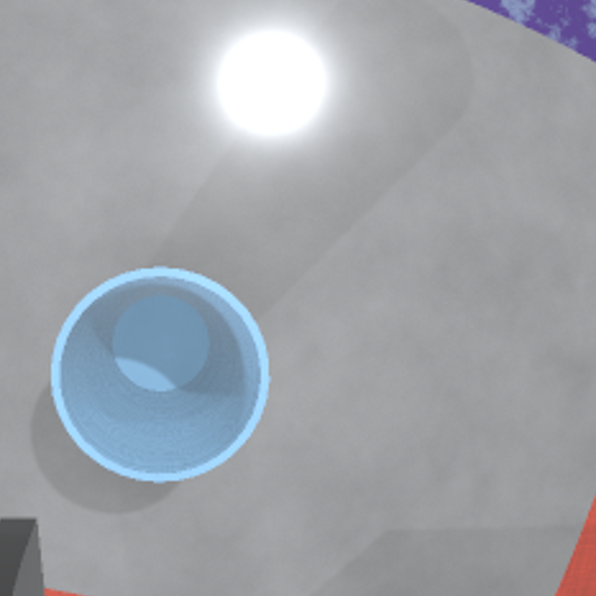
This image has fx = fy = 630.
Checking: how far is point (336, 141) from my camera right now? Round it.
31 cm
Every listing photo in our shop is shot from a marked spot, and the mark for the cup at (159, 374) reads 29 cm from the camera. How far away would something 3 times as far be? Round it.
87 cm
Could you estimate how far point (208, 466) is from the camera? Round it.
21 cm
